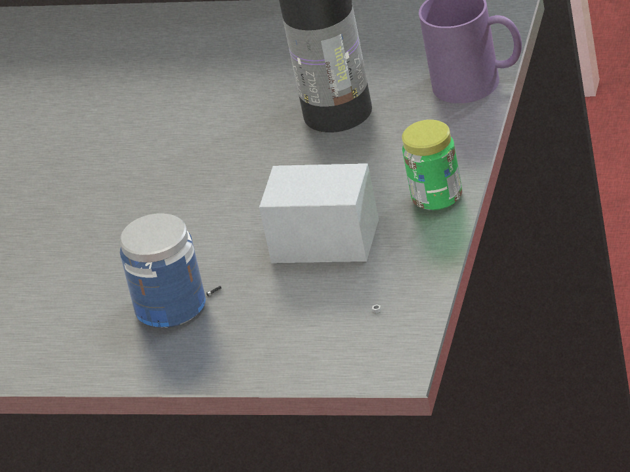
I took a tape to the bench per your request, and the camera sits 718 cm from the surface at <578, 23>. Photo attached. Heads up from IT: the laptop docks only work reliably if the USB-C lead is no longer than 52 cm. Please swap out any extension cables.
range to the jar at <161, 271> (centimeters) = 499
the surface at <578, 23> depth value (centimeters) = 718
